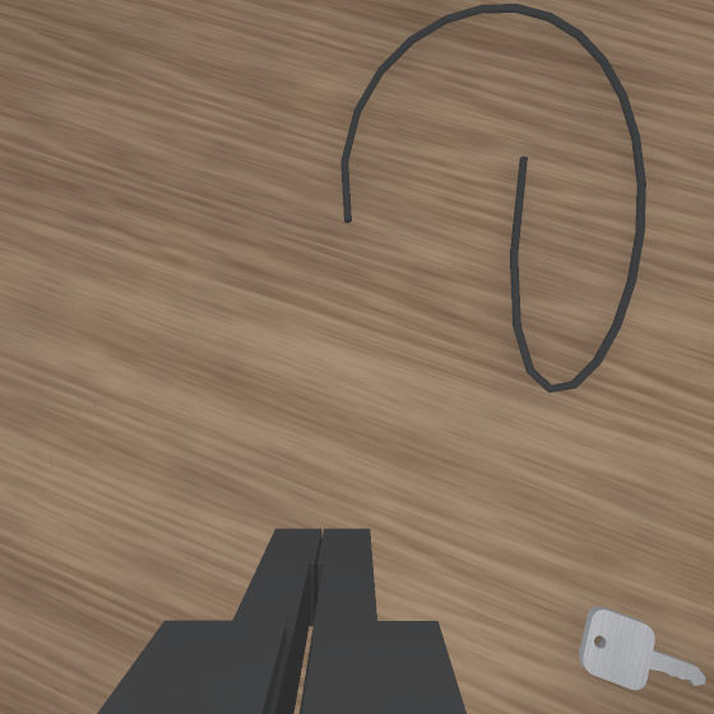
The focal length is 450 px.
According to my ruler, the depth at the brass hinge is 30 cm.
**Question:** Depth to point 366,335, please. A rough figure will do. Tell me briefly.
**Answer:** Point 366,335 has a depth from the camera of 18 cm.

